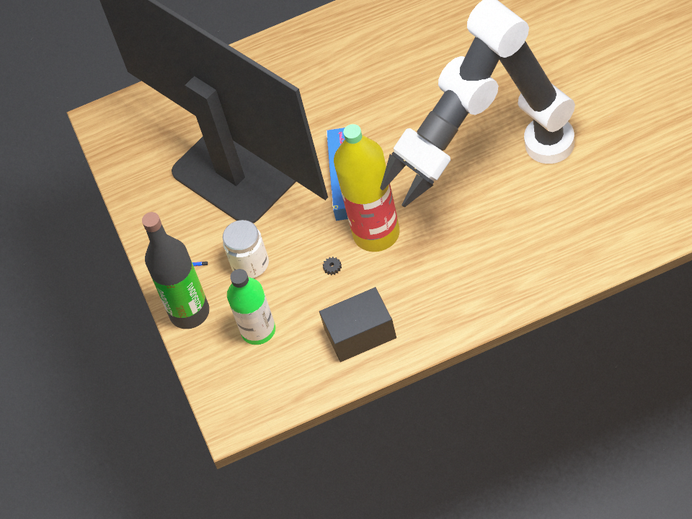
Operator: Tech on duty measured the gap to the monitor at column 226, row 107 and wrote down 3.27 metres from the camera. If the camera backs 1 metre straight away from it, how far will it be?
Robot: 4.27 metres
